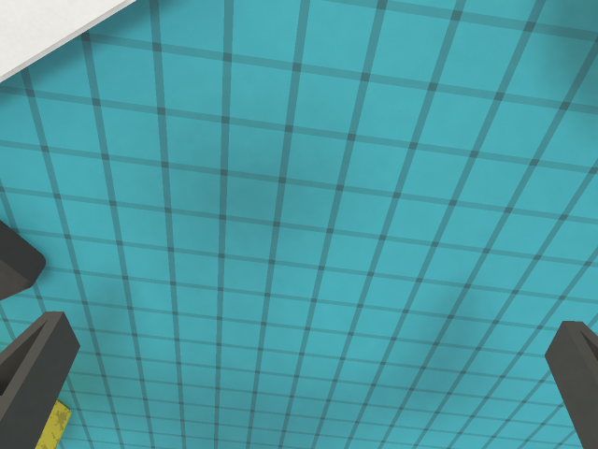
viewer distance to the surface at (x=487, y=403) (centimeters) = 19.2
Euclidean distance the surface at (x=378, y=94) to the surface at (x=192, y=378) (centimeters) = 13.8
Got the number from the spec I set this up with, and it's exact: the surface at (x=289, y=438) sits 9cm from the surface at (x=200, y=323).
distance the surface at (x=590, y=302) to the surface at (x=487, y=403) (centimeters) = 6.6
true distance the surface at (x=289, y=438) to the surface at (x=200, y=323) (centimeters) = 9
